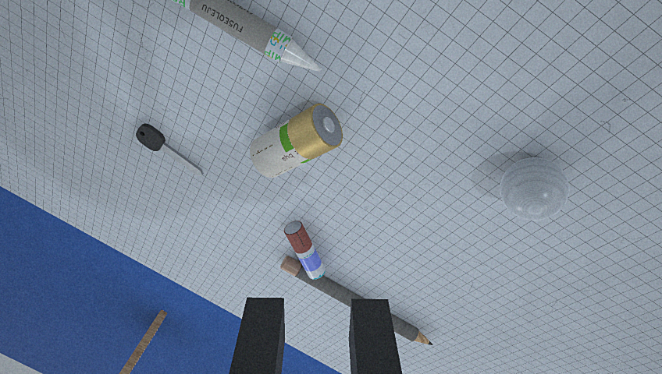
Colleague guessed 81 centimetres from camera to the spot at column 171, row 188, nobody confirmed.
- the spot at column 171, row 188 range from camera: 32.9 centimetres
